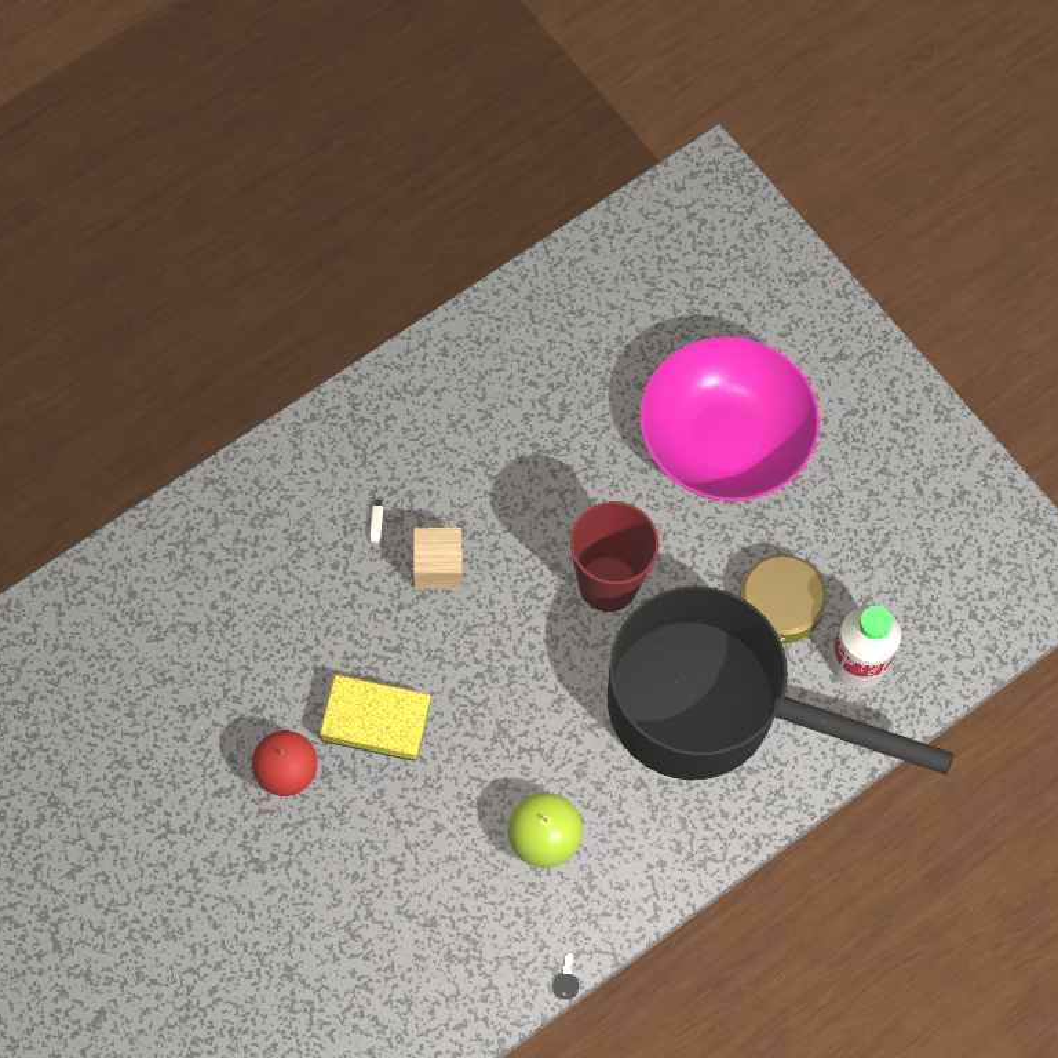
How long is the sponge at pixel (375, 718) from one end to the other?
about 0.1 m
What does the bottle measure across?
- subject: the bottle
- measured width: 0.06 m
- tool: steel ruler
0.06 m
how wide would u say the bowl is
about 0.19 m
